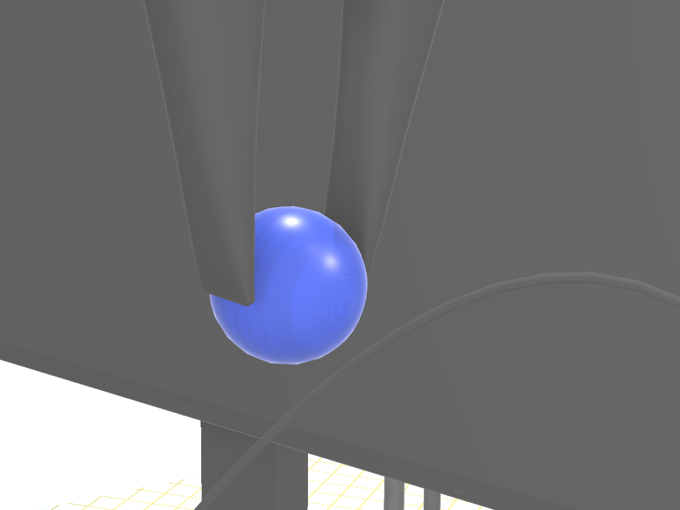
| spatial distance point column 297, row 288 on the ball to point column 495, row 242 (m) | 0.255 |
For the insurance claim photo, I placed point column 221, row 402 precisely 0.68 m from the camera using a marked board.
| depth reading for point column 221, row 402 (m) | 0.68 |
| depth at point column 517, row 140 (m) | 0.54 |
